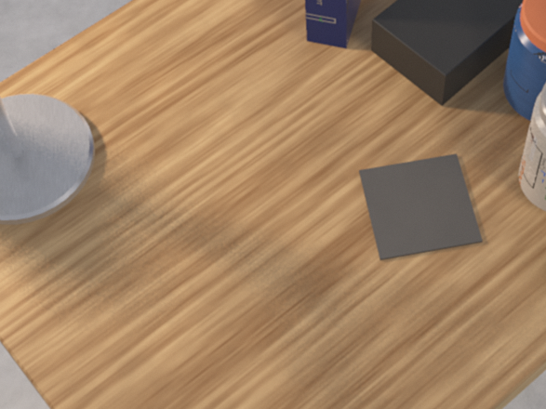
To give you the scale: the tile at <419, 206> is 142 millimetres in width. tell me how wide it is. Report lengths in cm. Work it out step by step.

Real size ~ 14.2 cm (given)
So the width is 14.2 cm.
